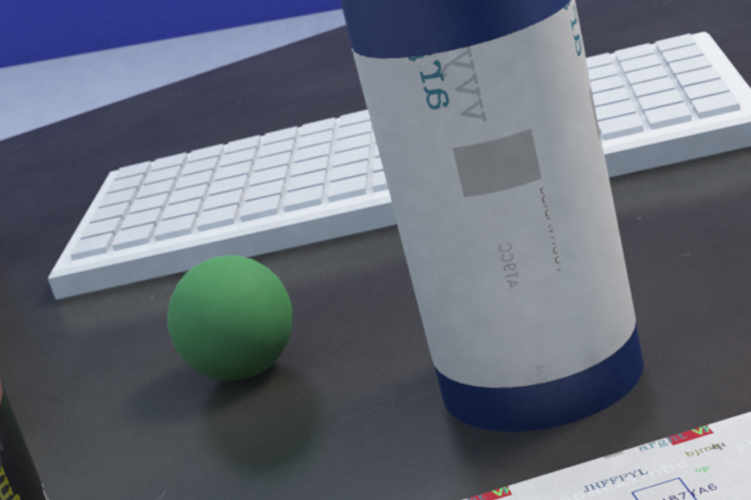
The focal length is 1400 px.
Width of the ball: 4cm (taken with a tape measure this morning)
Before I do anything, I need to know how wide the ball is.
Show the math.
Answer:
Actual span: about 4.0 cm (your figure)
No estimate is needed, so the answer is 4.0 cm.
